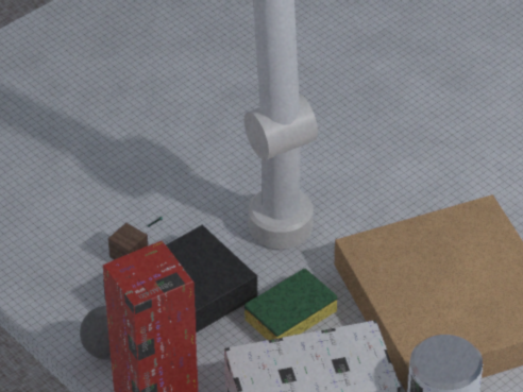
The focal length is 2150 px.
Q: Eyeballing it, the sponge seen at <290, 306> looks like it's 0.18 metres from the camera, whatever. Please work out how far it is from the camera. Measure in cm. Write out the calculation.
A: True size ≈ 9.3 cm
Endpoints: (256, 329), (325, 286)
Size in the image = √((325 - 256)² + (329 - 286)²) = 81 px
Depth = focal length × true size / size in the image = 2150 × 9.3 / 81 = 246.9 cm
